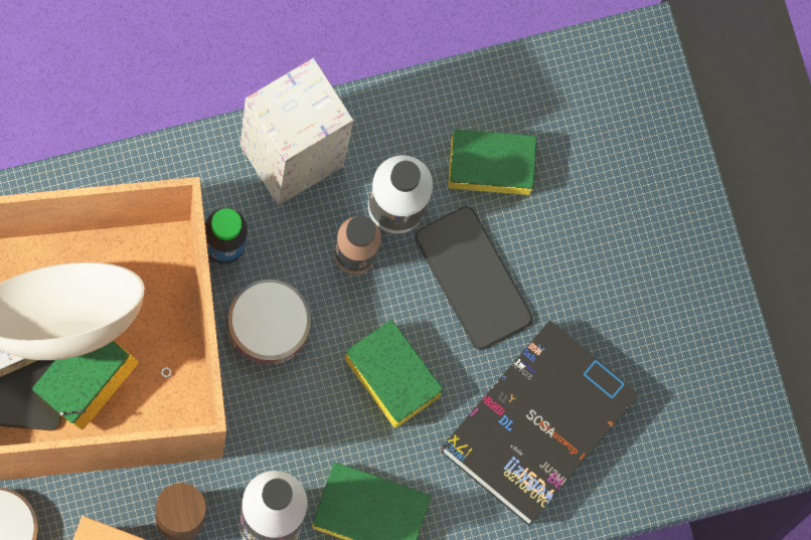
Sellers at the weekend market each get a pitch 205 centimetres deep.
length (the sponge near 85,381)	9 centimetres
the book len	18 centimetres
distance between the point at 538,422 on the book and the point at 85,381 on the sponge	47 centimetres
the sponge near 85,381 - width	6 centimetres
